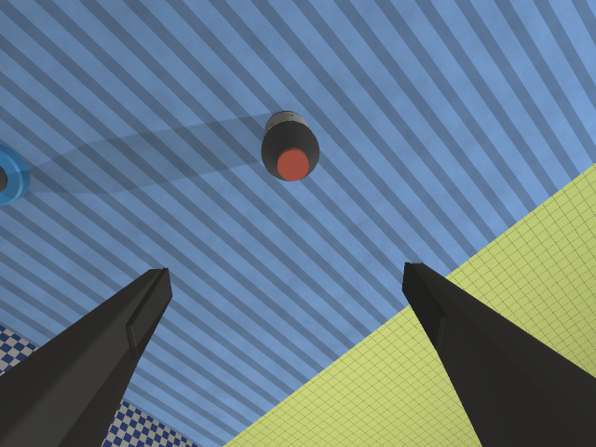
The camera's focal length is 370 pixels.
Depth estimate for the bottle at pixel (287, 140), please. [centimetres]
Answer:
37.3
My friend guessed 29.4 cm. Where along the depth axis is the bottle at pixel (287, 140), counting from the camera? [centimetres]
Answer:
37.3
